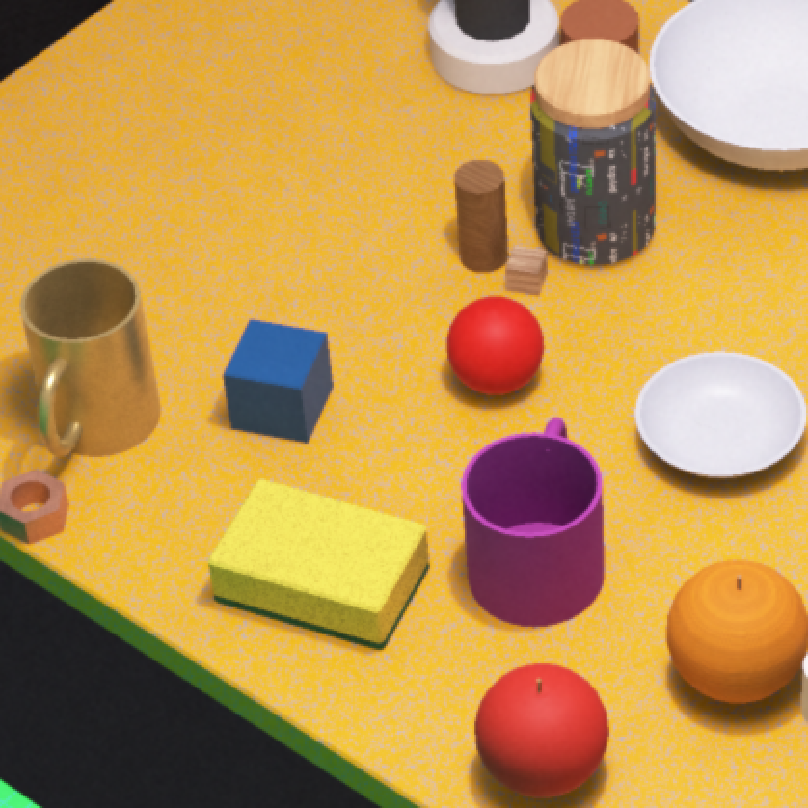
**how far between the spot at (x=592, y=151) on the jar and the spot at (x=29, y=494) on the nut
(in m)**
0.41

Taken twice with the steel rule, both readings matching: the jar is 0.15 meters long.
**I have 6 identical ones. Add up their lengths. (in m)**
0.9

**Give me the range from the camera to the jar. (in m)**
1.96

